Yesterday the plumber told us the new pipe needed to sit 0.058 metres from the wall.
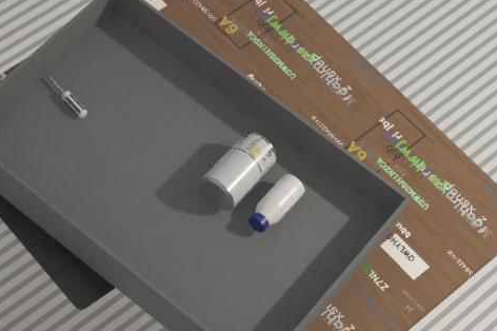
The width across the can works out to 0.06 metres.
